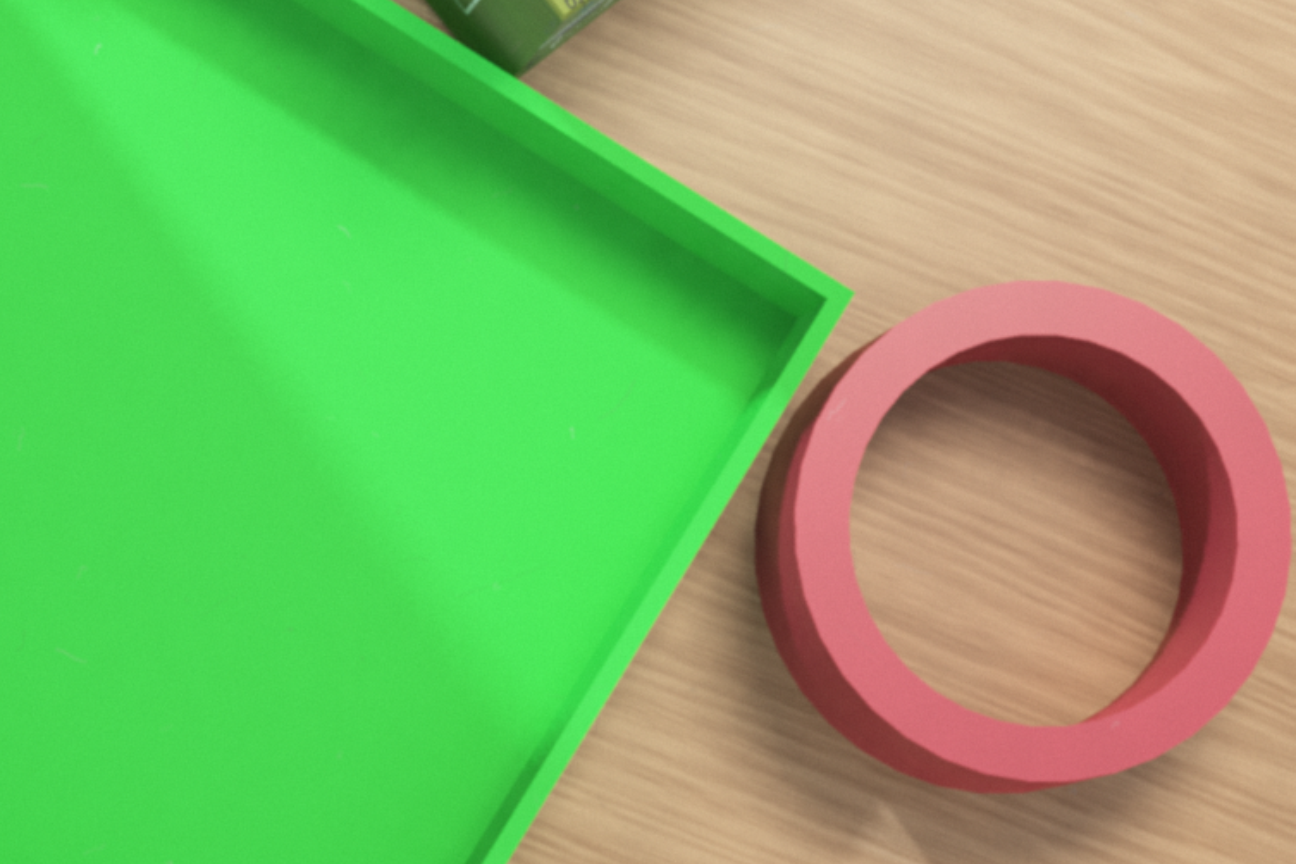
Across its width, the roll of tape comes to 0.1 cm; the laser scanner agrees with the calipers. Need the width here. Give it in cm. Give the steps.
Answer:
0.1 cm can't be right, so I'll go by the picture.
Distance ≈ 138.7 cm
Edge pixels: (795, 679), (1253, 404)
Size in the image = √((1253 - 795)² + (679 - 404)²) = 534 px
Focal length ≈ 7120 px
True size = distance × size in the image / focal length = 138.7 × 534 / 7120 = 10.4 cm
